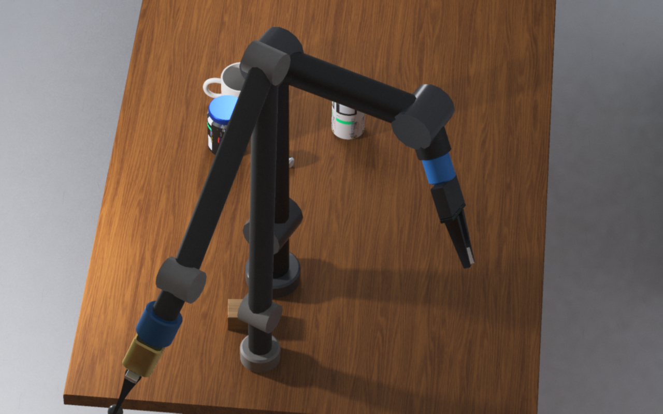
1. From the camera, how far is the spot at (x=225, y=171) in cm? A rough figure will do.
Maybe 429 cm.
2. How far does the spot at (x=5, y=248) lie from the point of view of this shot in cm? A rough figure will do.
Estimated at 605 cm.
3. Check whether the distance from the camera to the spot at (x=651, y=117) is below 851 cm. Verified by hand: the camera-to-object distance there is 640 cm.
yes
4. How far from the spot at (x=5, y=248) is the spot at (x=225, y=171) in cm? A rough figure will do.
Straight line: 186 cm.
